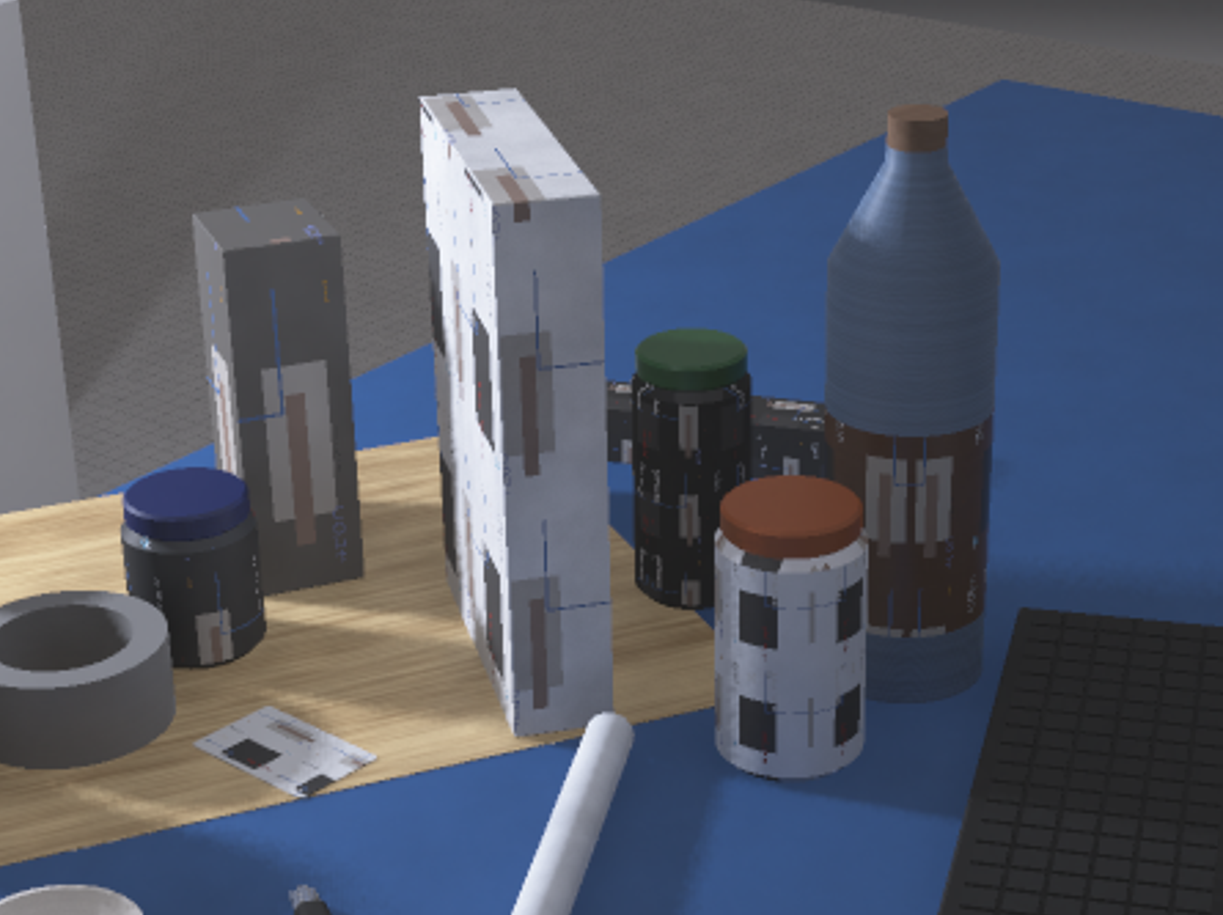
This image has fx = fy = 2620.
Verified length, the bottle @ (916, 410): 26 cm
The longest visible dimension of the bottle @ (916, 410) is 26 cm.
